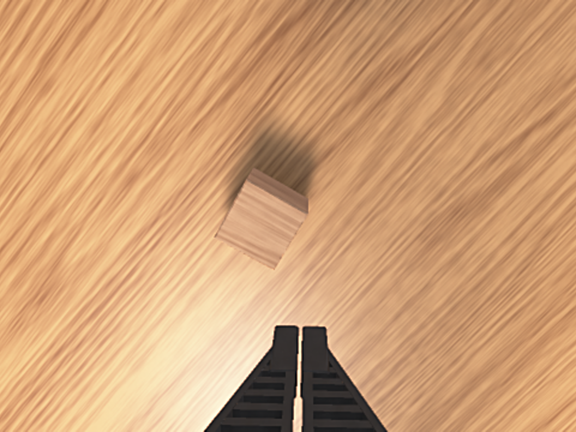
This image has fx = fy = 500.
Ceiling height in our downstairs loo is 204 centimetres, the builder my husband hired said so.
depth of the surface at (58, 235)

Approximately 31 centimetres.

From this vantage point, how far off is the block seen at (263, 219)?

Depth: 26 centimetres.

